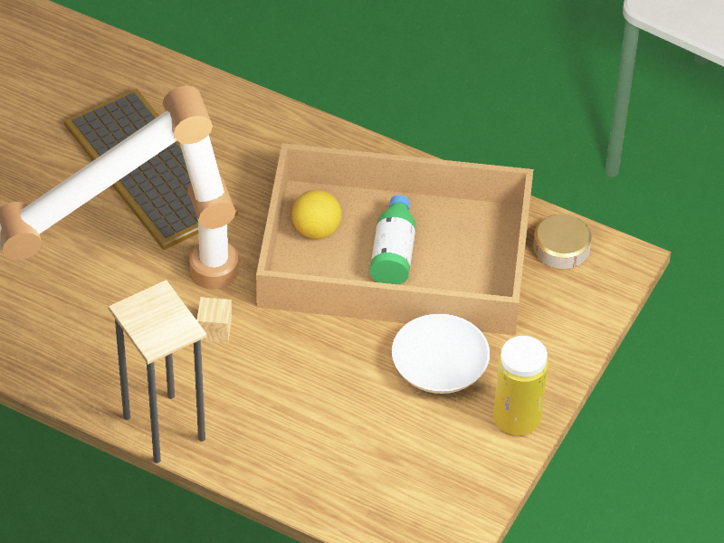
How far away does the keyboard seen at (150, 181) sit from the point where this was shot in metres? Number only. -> 3.88
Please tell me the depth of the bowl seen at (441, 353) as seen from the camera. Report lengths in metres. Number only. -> 3.7
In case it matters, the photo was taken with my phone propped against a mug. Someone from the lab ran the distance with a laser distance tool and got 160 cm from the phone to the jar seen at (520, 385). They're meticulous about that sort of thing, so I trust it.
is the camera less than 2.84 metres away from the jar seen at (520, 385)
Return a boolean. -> True
